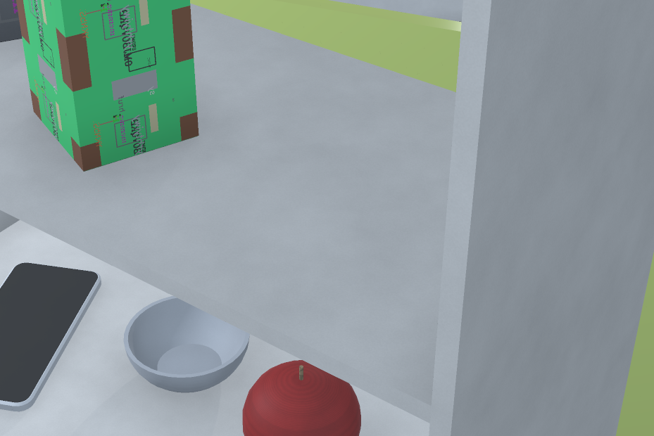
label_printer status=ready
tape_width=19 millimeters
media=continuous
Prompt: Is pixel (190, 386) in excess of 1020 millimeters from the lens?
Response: No

